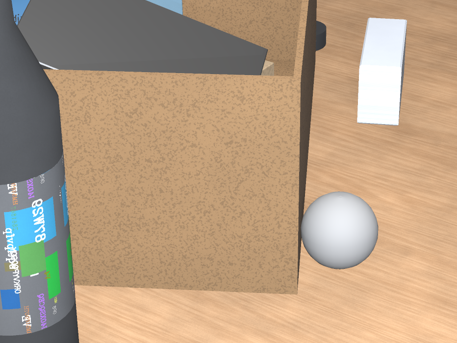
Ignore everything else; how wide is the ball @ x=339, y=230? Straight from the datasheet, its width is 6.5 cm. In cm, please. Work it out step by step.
Physical size = 6.5 cm (given)
There's nothing to calculate: the width is 6.5 cm.
